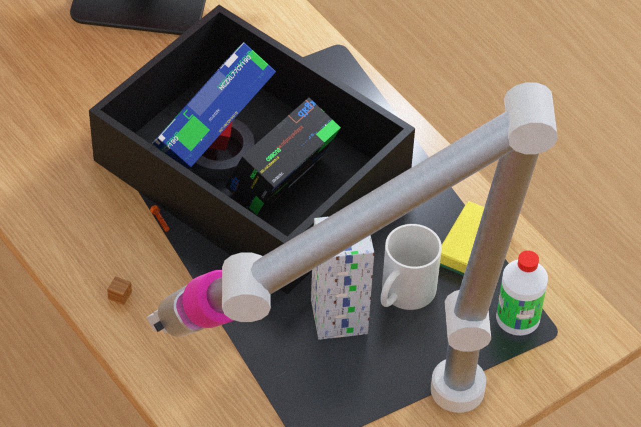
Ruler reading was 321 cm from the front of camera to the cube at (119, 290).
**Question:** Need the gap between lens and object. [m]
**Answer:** 3.21

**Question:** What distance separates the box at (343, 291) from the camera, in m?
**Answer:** 3.1

